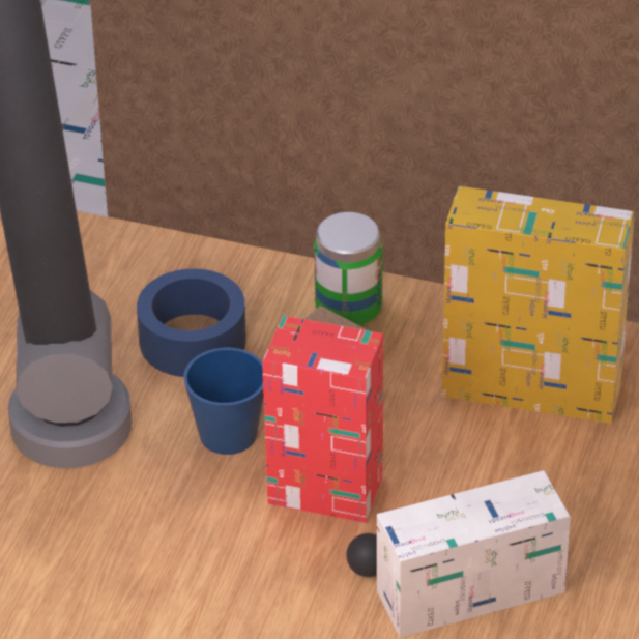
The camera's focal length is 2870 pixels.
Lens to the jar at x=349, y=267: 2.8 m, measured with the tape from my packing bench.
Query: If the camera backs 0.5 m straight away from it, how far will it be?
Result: 3.3 m
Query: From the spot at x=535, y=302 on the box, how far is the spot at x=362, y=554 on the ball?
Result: 0.29 m
